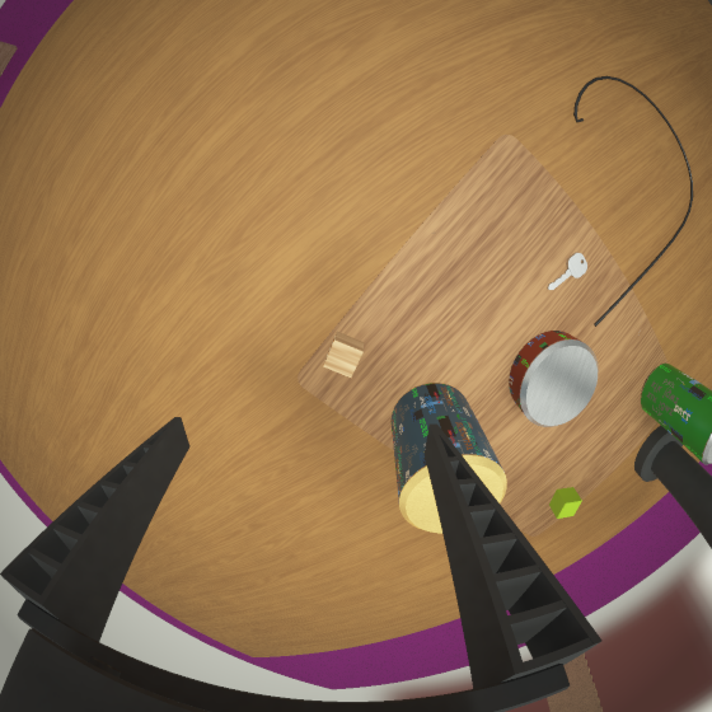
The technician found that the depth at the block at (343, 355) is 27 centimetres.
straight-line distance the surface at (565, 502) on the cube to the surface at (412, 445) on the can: 27.7 centimetres
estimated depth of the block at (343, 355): 27 centimetres
